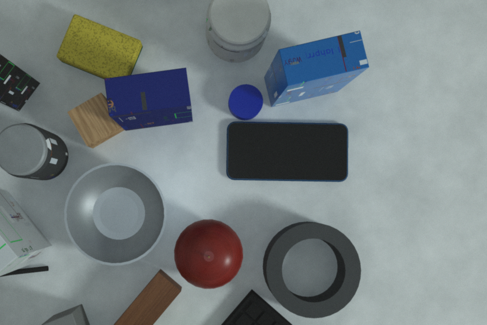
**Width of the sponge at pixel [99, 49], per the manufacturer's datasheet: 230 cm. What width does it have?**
230 cm can't be right. It looks like about 6.2 cm.

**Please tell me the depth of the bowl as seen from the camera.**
around 87.1 cm

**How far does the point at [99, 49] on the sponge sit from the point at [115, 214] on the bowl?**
around 20.8 cm

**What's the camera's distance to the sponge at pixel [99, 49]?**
around 85.5 cm

